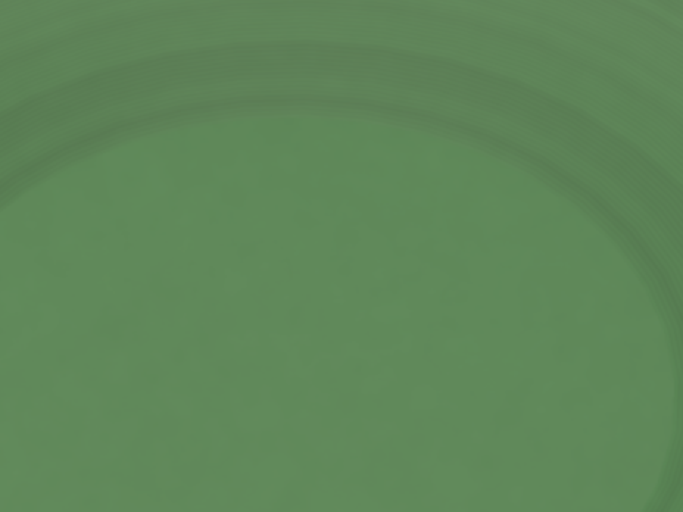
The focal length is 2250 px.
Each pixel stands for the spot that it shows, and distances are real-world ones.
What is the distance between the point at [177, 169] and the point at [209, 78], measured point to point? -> 15 millimeters
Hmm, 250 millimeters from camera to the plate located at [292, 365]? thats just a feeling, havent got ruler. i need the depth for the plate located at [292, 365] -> 247 millimeters
